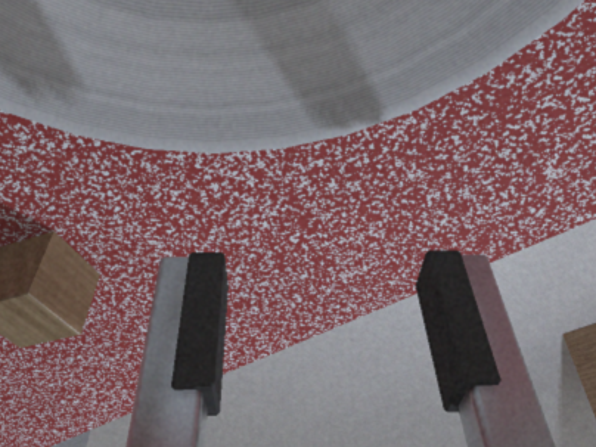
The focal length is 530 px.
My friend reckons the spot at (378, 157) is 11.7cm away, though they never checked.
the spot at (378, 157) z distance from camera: 14.4cm
